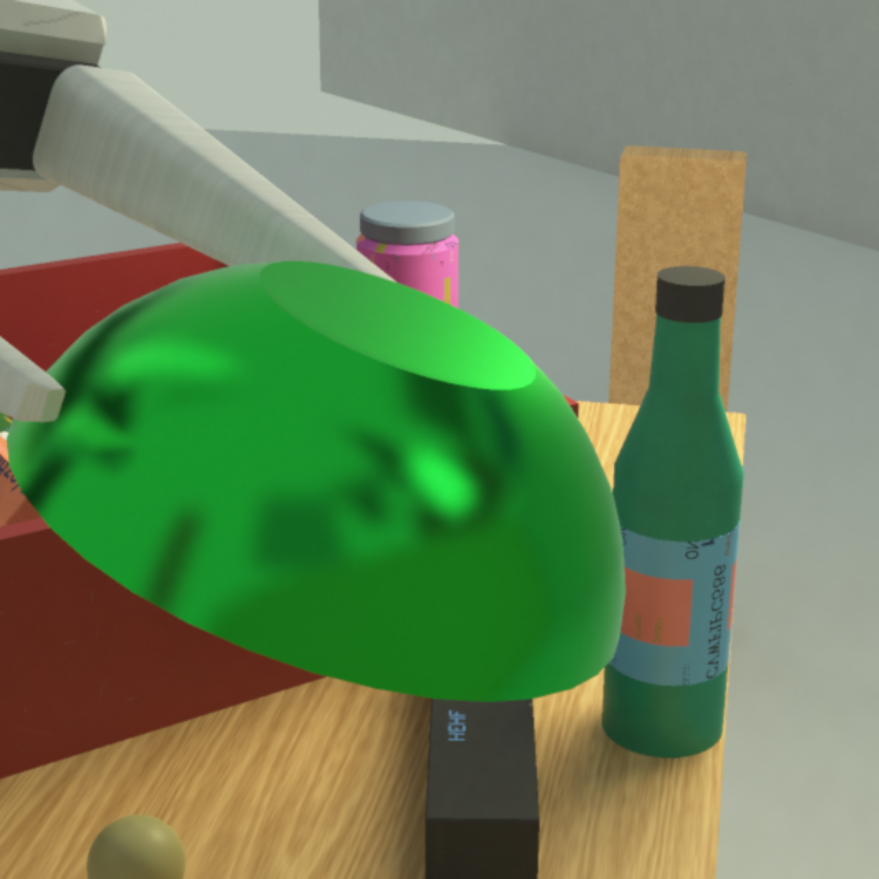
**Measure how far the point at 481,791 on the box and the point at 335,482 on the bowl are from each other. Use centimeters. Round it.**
roughly 53 centimeters

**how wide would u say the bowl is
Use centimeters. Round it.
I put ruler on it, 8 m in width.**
Roughly 8 centimeters. The 8 m figure must have the wrong number or unit.

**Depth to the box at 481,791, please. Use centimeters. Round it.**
roughly 70 centimeters

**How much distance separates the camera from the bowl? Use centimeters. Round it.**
roughly 18 centimeters

